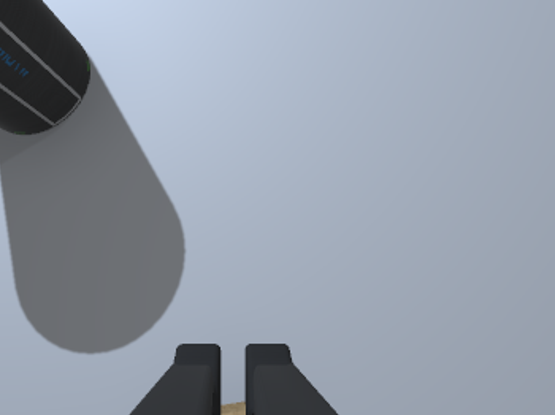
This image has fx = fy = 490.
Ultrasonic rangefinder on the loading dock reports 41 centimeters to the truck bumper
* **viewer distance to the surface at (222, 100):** 25 centimeters.
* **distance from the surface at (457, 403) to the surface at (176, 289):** 13 centimeters.
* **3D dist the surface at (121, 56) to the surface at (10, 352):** 16 centimeters.
